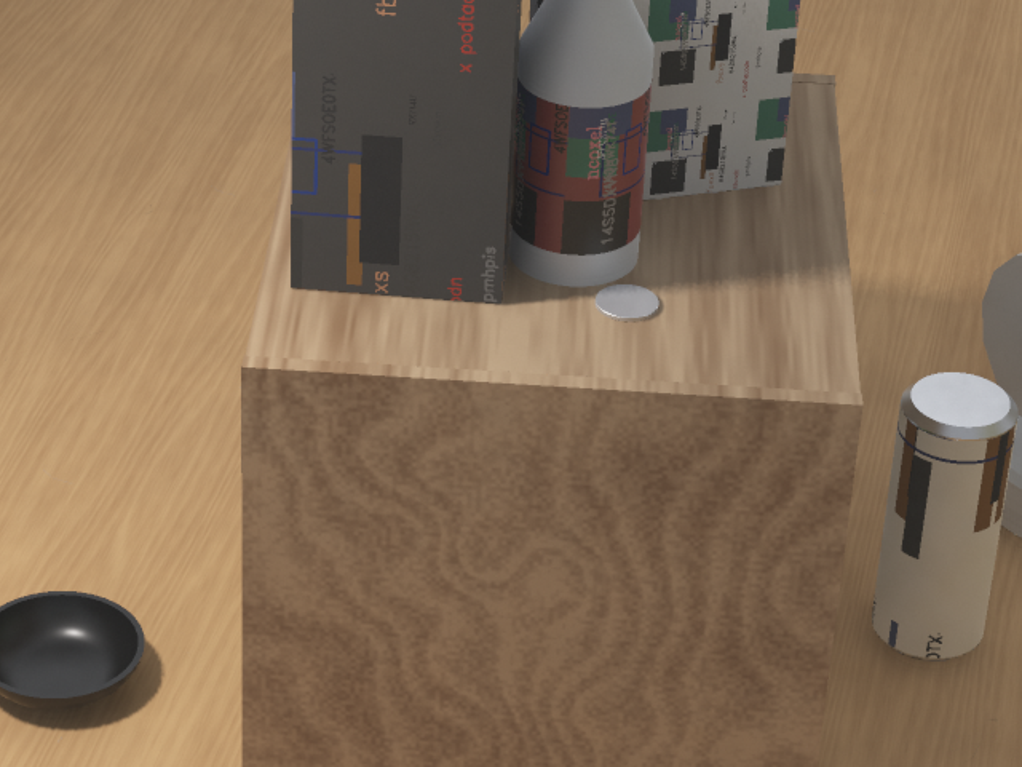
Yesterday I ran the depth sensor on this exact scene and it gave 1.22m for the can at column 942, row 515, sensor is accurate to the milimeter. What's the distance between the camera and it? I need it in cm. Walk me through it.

Depth = 122.0 cm (your figure)
So the depth is 122.0 cm.
